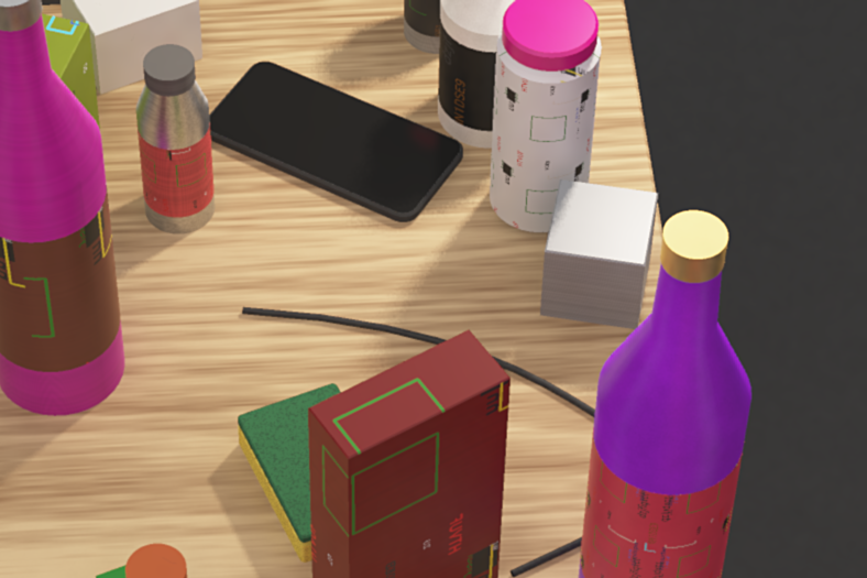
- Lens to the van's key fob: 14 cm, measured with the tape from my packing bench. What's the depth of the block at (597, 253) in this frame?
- I'd estimate 163 cm.
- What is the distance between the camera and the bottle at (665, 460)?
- Close to 139 cm.
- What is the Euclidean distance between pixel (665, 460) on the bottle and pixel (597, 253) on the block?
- Straight line: 27 cm.
